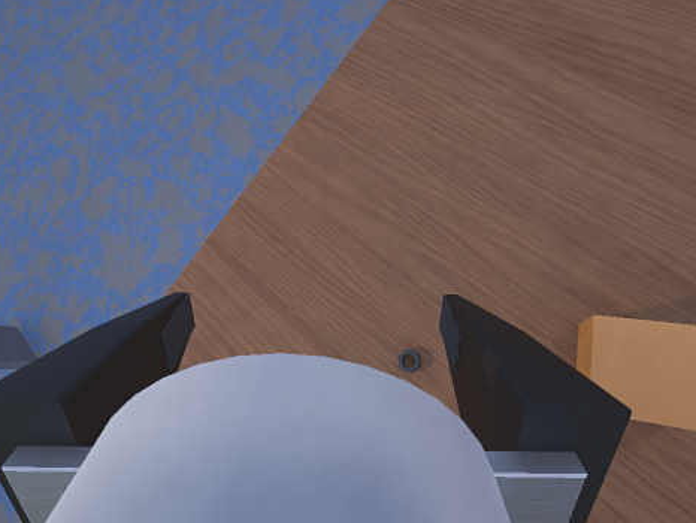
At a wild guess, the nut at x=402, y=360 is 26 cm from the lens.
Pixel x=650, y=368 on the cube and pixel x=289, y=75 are 153 cm apart.
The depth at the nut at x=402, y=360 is 27 cm.
